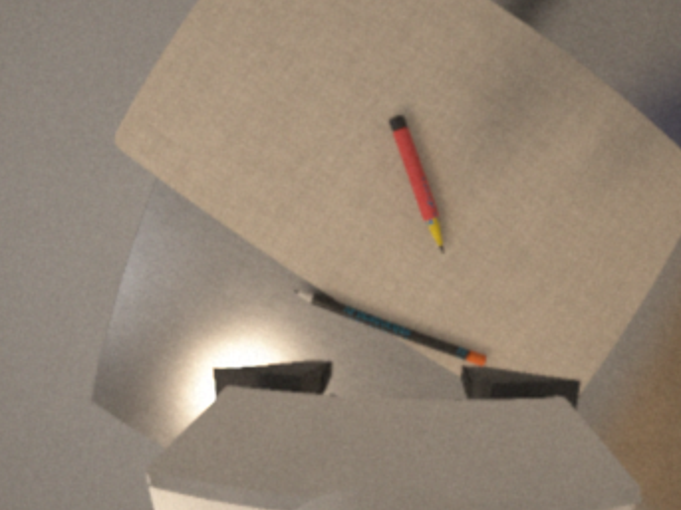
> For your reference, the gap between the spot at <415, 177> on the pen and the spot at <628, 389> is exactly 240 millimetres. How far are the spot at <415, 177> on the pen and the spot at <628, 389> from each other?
240 millimetres
